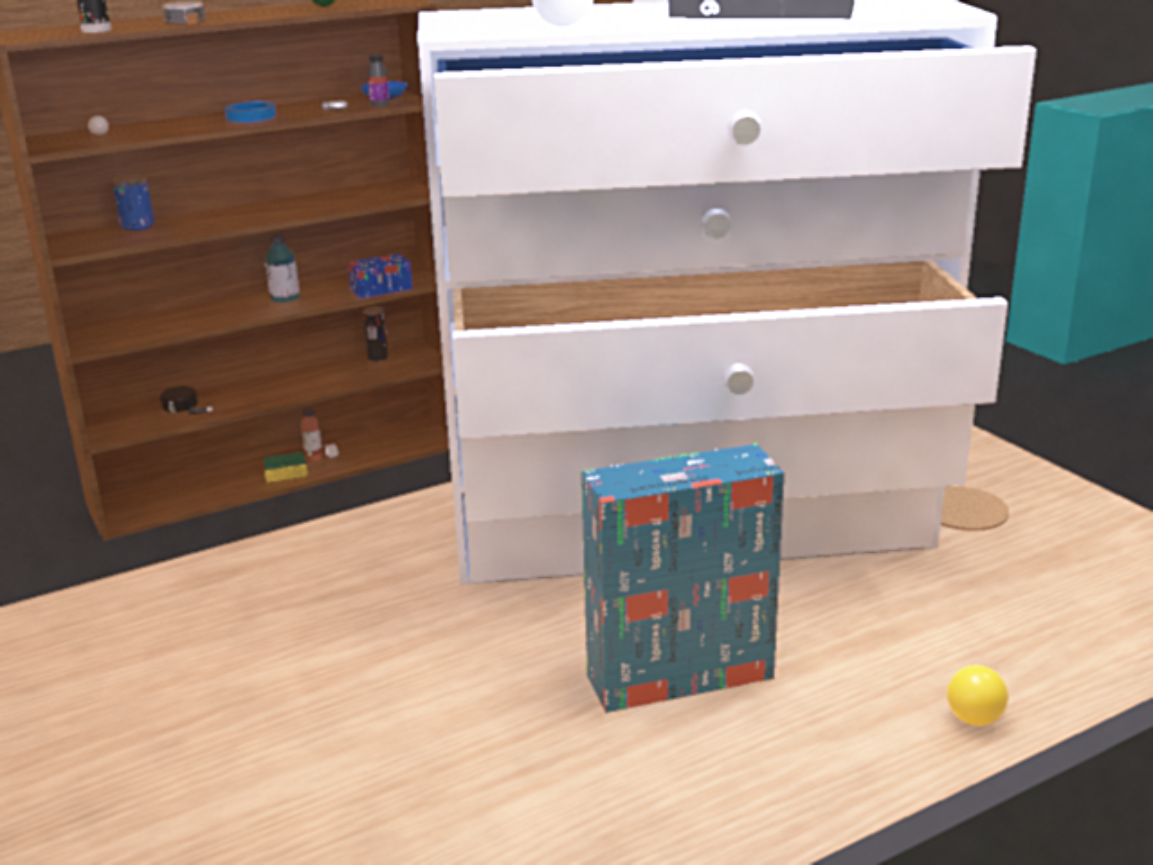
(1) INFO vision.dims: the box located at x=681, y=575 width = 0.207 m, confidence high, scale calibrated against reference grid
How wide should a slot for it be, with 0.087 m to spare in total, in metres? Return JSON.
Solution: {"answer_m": 0.294}
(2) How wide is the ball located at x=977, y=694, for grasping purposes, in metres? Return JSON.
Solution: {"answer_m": 0.059}
